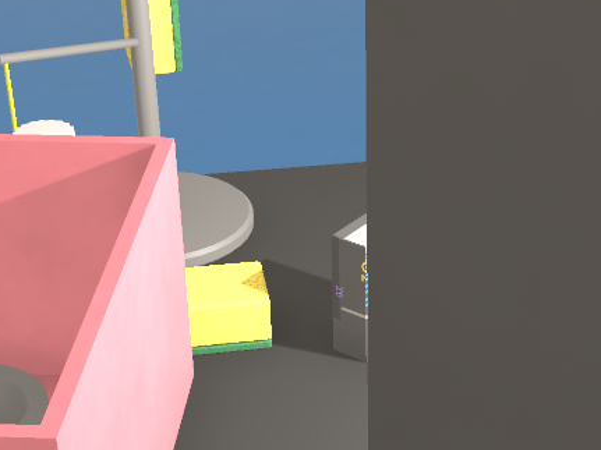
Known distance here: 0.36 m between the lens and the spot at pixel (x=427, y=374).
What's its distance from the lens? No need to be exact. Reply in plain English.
The depth of the spot at pixel (x=427, y=374) is 0.36 m.

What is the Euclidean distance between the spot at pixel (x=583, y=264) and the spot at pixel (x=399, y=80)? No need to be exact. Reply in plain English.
Between the spot at pixel (x=583, y=264) and the spot at pixel (x=399, y=80), the distance is 0.06 m.

